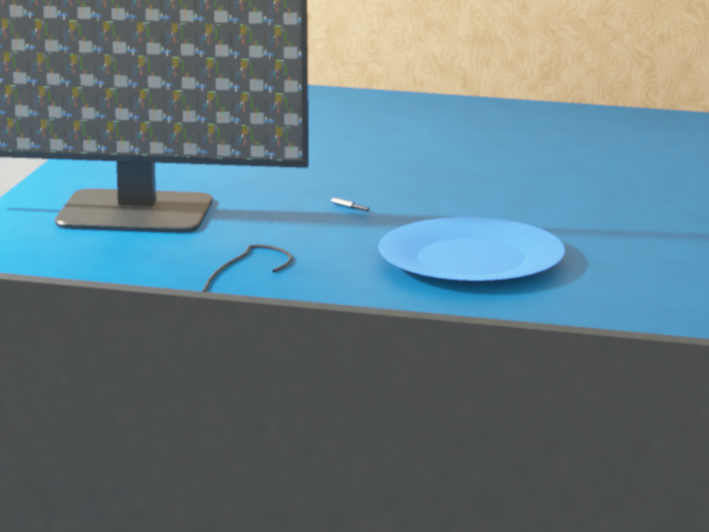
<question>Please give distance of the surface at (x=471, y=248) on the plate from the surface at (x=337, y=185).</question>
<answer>Just about 36 centimetres.</answer>
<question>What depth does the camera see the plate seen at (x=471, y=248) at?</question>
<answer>Estimated at 318 centimetres.</answer>
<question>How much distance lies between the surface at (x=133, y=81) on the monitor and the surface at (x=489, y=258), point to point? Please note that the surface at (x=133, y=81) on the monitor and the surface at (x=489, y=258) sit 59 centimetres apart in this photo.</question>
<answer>That's given as 59 centimetres.</answer>
